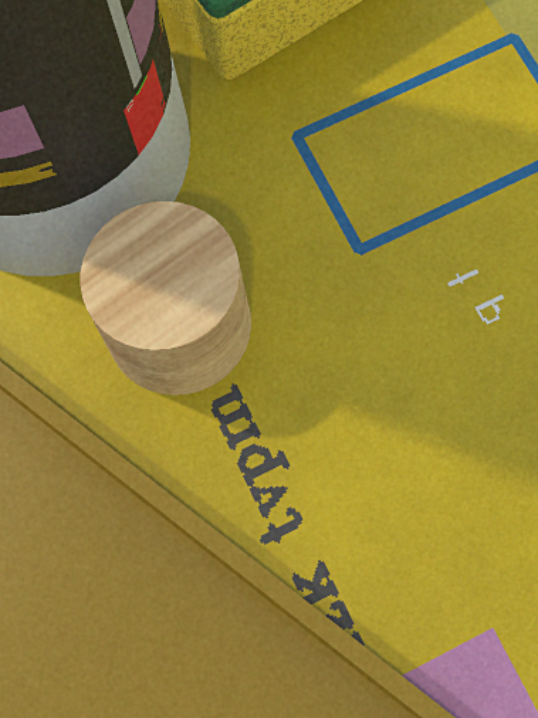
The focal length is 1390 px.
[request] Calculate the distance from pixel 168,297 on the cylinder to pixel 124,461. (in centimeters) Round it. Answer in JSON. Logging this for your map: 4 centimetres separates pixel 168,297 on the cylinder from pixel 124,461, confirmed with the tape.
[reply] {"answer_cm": 4}
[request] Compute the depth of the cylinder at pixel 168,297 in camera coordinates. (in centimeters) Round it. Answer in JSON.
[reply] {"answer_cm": 31}
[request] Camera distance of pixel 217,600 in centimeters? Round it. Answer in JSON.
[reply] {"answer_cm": 32}
